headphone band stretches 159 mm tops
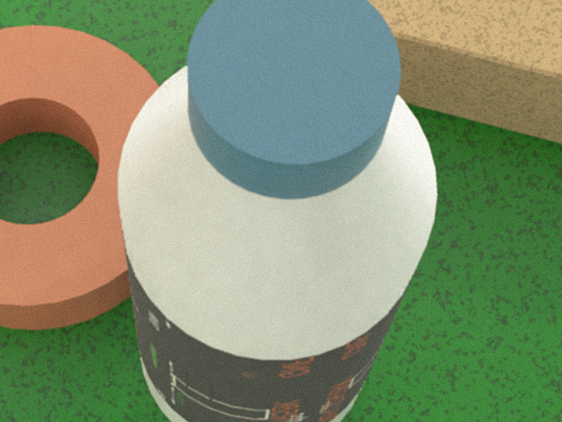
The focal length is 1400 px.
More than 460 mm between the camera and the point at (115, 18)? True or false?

False

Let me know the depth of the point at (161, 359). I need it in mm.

274 mm

